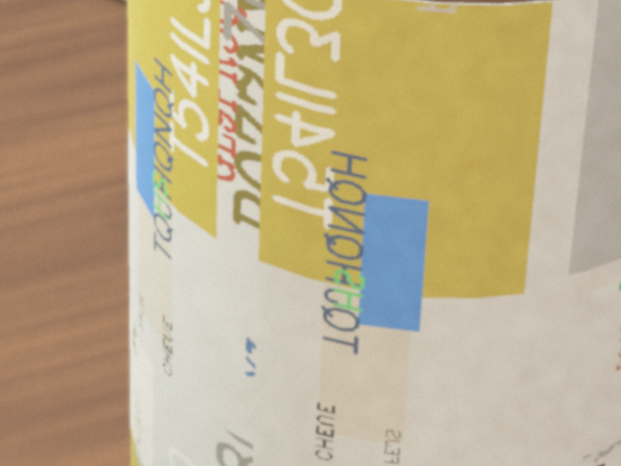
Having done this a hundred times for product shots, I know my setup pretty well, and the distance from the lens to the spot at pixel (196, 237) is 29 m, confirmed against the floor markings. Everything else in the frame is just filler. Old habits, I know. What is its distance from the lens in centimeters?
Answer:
That 29 m doesn't fit this picture. I'd estimate 29.1 centimetres.
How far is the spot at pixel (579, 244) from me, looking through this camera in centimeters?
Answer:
28.1 centimetres
